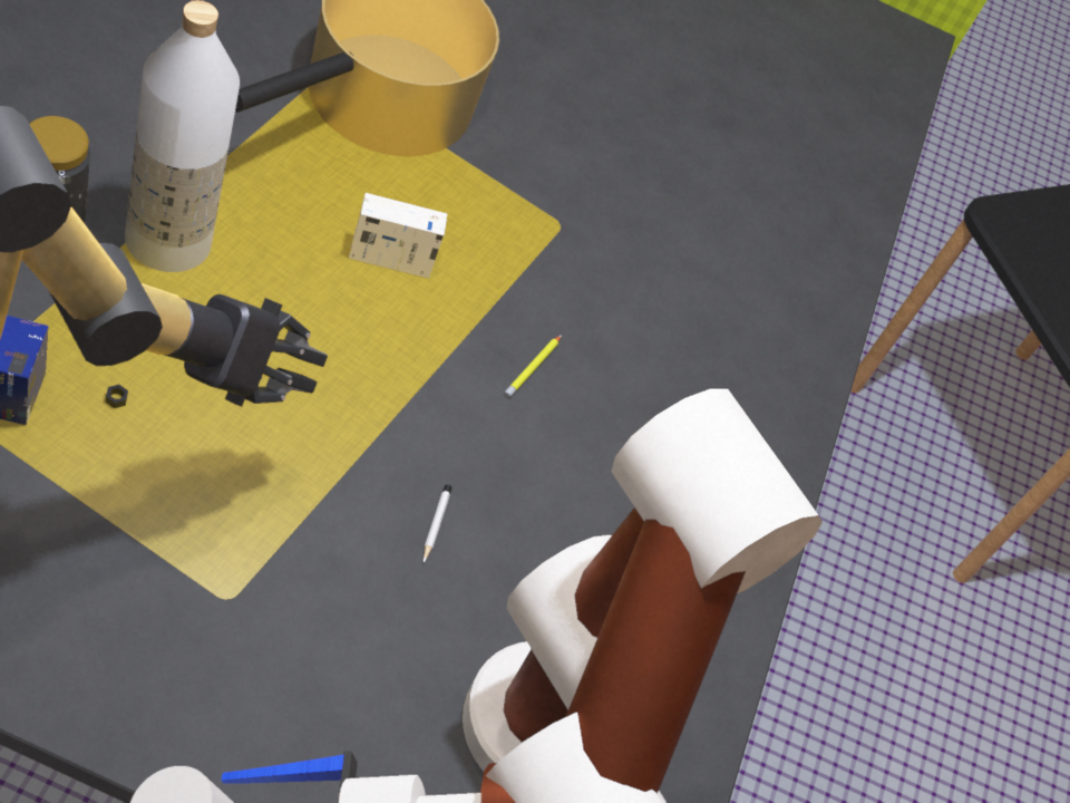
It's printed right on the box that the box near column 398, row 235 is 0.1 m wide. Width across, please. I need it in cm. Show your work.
Physical size = 10.0 cm (from the question)
No estimate is needed, so the answer is 10.0 cm.
